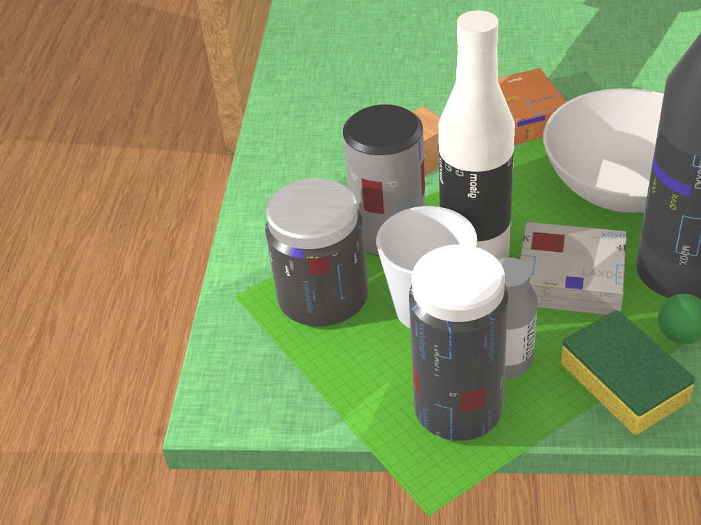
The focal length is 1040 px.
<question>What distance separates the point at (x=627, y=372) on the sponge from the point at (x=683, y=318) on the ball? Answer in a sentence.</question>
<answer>Measured point to point, the point at (x=627, y=372) on the sponge and the point at (x=683, y=318) on the ball are 0.069 m apart.</answer>
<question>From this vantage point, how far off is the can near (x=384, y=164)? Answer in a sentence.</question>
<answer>Seen from the camera, the can near (x=384, y=164) lies at a depth of 0.84 m.</answer>
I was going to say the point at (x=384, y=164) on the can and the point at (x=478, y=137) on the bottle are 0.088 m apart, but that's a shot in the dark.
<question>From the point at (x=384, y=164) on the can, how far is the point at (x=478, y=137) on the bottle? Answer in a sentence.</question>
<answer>The 3D distance between the point at (x=384, y=164) on the can and the point at (x=478, y=137) on the bottle comes to 0.086 m.</answer>
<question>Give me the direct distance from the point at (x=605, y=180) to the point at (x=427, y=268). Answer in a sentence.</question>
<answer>The Euclidean distance from the point at (x=605, y=180) to the point at (x=427, y=268) measures 0.334 m.</answer>
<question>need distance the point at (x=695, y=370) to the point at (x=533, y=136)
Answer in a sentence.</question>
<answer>Measured point to point, the point at (x=695, y=370) and the point at (x=533, y=136) are 0.311 m apart.</answer>
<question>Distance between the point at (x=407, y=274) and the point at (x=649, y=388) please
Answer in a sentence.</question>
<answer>The point at (x=407, y=274) and the point at (x=649, y=388) are 0.197 m apart.</answer>
